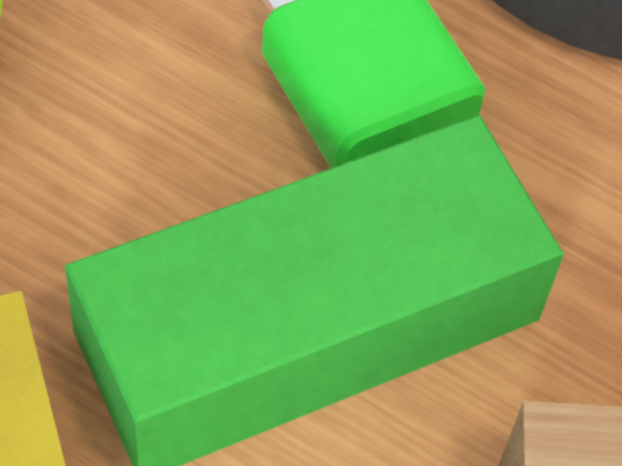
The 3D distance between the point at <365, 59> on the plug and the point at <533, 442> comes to 0.11 m.
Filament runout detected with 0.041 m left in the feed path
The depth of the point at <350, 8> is 0.423 m.
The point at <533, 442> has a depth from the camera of 0.352 m.
